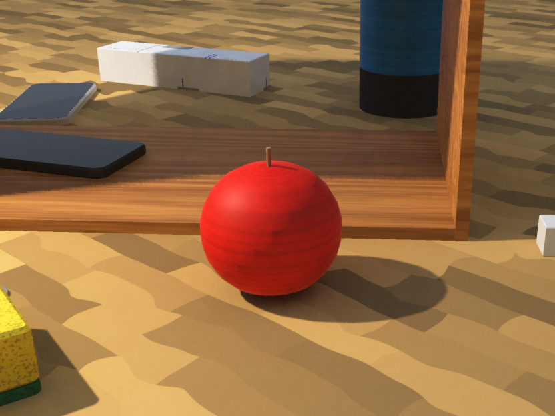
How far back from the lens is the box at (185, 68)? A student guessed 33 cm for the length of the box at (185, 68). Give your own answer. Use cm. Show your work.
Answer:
Physical size: about 19.5 cm
Edge pixels: (99, 61), (270, 76)
Size in pixels = sqrt((270 - 99)^2 + (76 - 61)^2) = 172 px
Focal length: about 820 px
Depth = focal length * physical size / size in pixels = 820 * 19.5 / 172 = 93.0 cm
